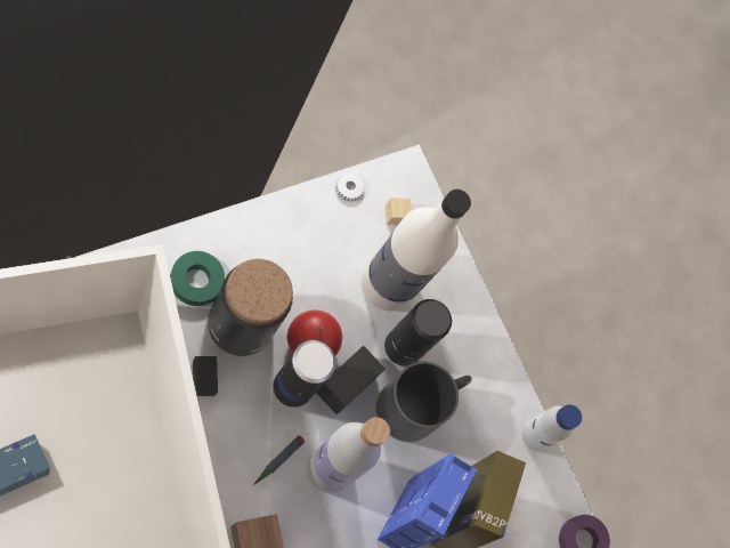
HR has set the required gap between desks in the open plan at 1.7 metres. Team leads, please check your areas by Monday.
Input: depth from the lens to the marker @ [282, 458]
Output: Approximately 1.66 metres.
